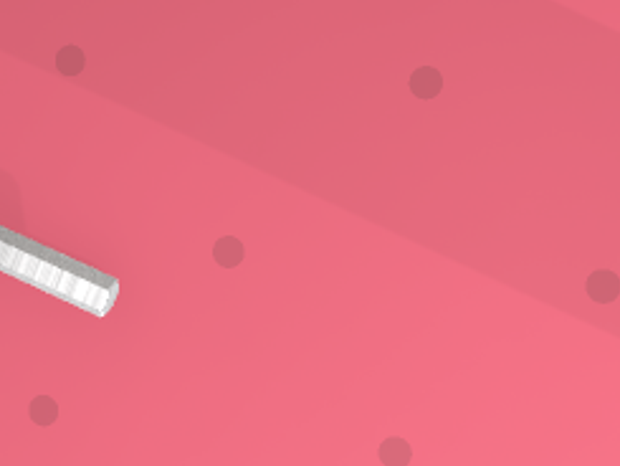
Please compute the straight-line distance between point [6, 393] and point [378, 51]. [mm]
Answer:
~115 mm
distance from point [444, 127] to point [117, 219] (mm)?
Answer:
approx 75 mm
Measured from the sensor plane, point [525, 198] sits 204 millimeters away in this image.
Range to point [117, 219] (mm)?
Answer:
214 mm.
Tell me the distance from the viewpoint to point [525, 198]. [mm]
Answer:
That's 204 mm.
